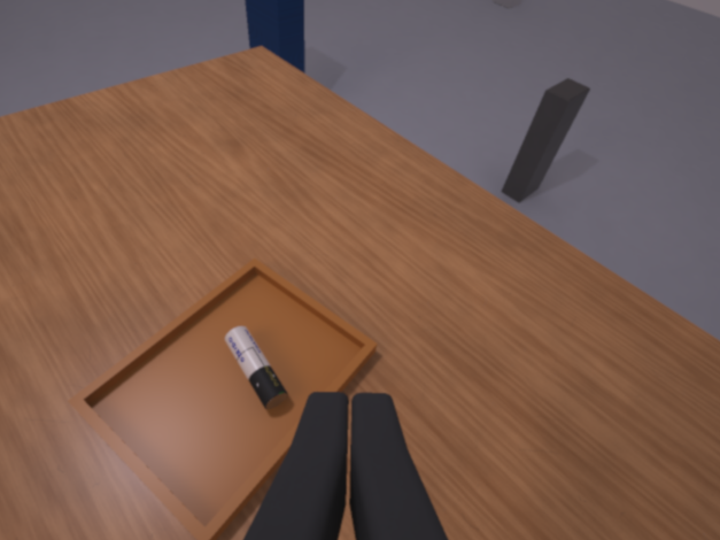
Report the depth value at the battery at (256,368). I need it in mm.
236

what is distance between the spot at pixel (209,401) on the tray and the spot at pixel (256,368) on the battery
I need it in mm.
32

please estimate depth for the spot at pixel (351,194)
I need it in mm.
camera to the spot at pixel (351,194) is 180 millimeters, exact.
180

